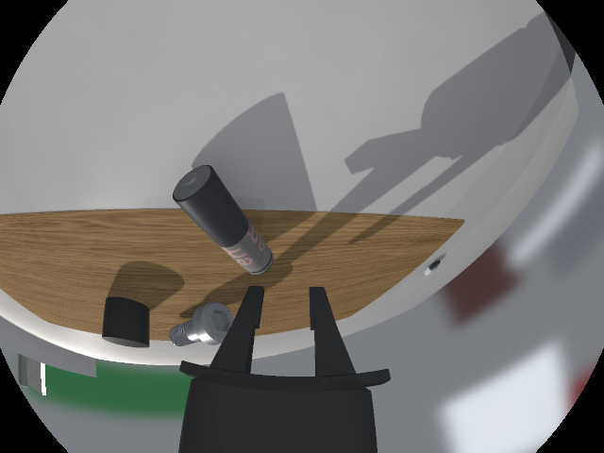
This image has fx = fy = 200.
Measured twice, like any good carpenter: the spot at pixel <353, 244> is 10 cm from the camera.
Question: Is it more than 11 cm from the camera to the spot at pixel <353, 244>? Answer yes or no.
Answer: no

